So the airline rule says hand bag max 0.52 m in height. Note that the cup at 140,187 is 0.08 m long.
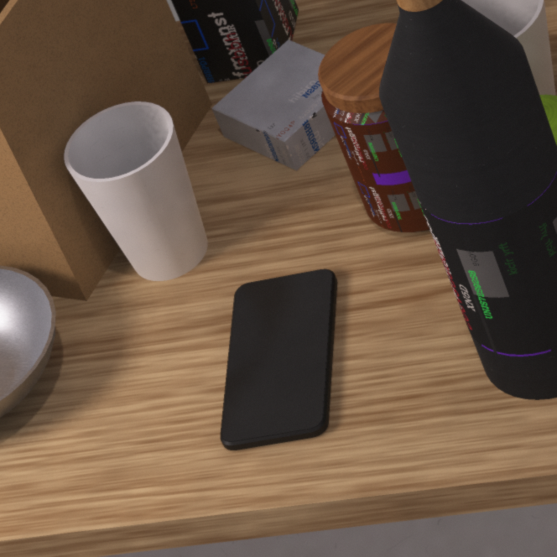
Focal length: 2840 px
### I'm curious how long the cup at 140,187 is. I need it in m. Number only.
0.08

